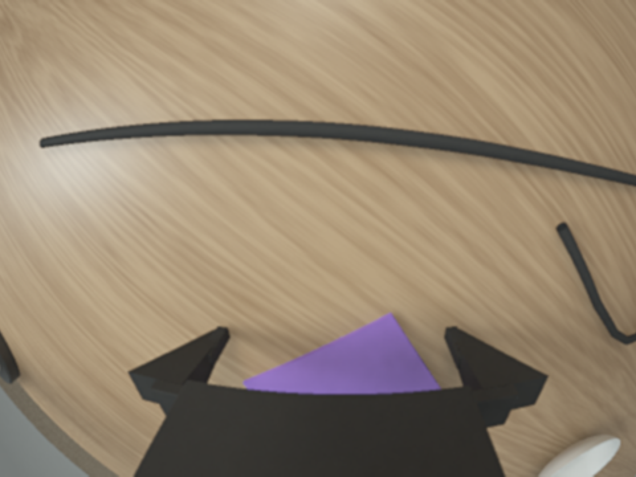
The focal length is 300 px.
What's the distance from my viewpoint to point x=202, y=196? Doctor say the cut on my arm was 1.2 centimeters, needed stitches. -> That's 11.9 centimeters.
